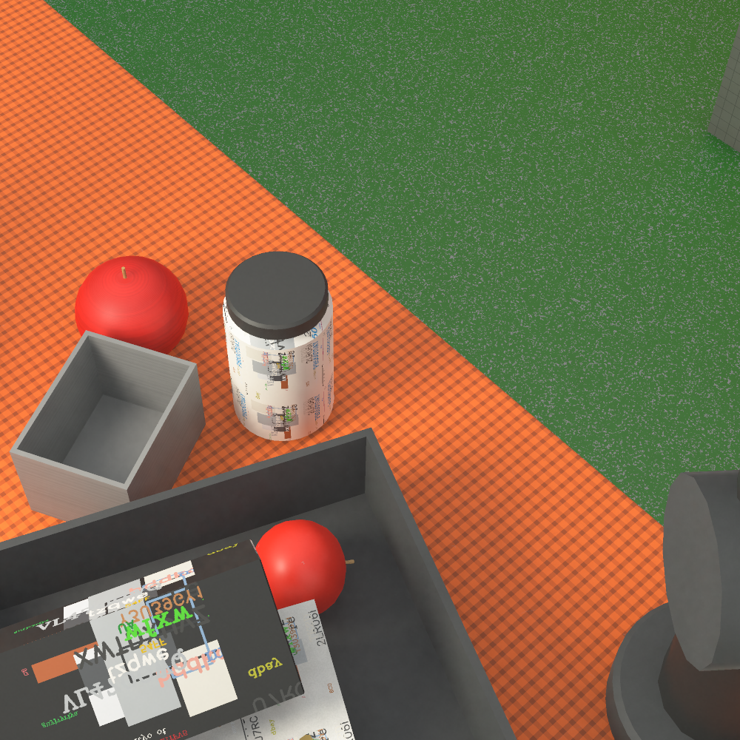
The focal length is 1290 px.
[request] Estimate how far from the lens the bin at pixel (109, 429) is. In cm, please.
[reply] 94.6
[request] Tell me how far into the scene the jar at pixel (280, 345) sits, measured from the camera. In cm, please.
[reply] 85.3
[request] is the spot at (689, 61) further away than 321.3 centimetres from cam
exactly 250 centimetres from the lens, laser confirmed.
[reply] nope
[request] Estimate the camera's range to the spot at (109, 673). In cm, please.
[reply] 70.1
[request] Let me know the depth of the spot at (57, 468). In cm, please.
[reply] 83.2
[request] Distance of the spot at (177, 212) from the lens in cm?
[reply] 106.9
